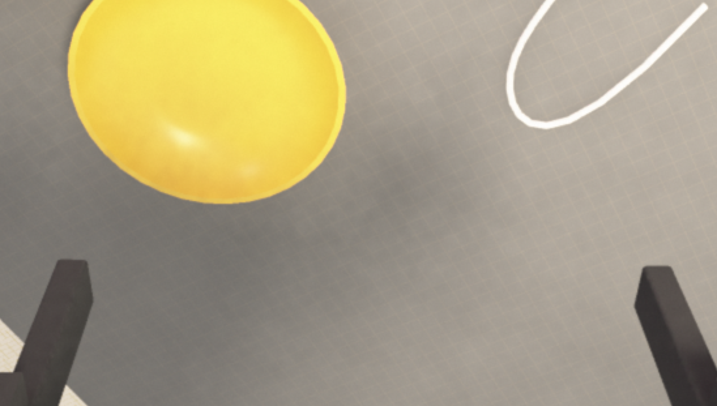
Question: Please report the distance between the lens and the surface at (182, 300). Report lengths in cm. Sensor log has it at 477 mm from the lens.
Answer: 47.7 centimeters

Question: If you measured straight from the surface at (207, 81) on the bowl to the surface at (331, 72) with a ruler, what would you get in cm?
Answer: 5.6 centimeters

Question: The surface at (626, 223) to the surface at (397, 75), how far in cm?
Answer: 12.5 centimeters

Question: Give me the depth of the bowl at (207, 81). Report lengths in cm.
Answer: 40.2 centimeters

